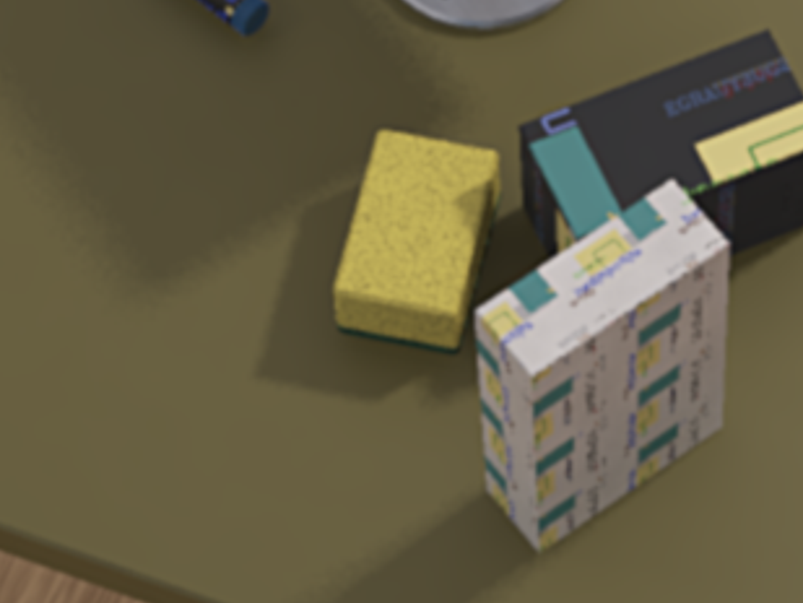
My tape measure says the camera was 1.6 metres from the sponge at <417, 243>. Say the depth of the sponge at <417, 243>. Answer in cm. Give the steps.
Depth ≈ 160.0 cm (your figure)
Answer: 160.0 cm
